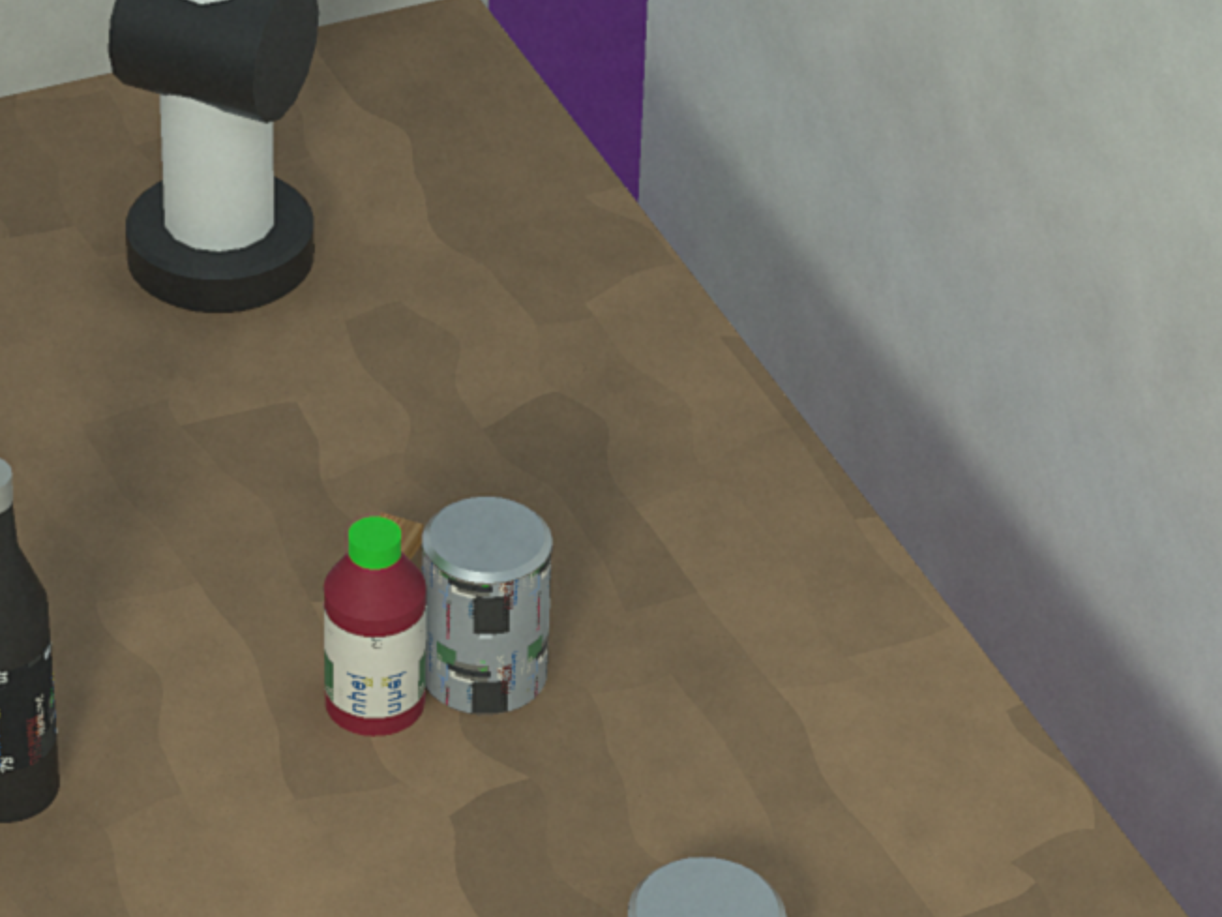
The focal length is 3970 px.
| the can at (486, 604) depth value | 2.25 m |
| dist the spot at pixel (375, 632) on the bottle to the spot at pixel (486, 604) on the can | 0.06 m |
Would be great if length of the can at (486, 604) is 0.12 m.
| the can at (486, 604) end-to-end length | 0.13 m |
